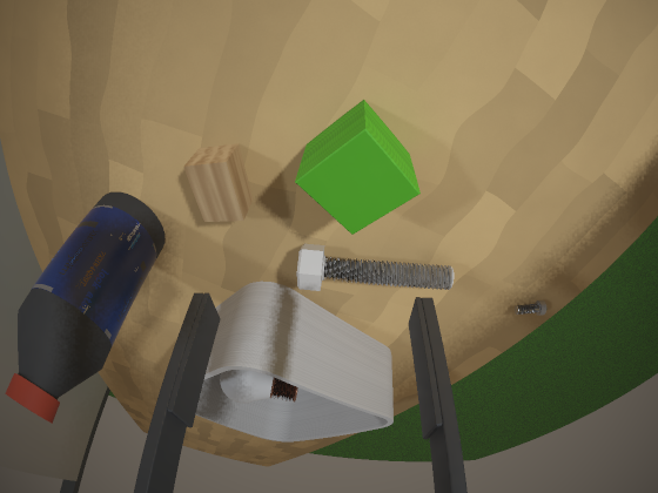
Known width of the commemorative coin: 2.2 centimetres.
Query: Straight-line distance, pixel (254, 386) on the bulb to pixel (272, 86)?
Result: approximately 26.2 centimetres
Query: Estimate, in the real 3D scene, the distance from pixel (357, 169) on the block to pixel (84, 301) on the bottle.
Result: approximately 14.9 centimetres
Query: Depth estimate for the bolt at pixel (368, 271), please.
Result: approximately 19.3 centimetres
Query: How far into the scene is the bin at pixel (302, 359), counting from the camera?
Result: approximately 20.6 centimetres
